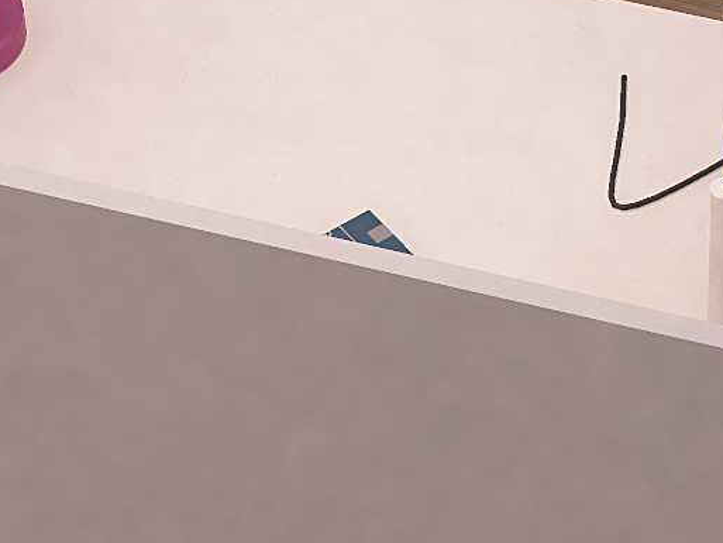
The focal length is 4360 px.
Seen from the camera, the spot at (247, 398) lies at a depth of 3.16 metres.
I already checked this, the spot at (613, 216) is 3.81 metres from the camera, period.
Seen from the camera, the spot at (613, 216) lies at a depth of 3.81 metres.
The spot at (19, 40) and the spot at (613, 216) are 0.57 metres apart.
